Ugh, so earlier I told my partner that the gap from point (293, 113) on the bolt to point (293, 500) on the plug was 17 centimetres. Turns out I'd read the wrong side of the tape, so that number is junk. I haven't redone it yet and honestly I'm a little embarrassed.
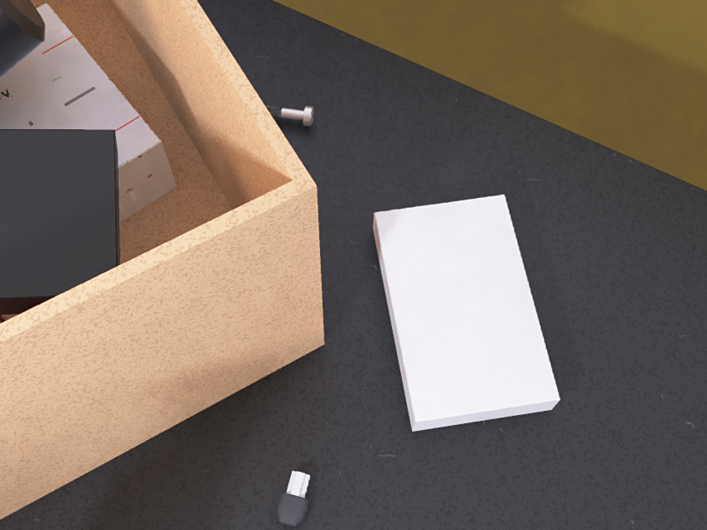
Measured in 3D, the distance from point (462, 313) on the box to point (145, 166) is 24 centimetres.
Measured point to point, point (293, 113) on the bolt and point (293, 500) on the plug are 29 centimetres apart.
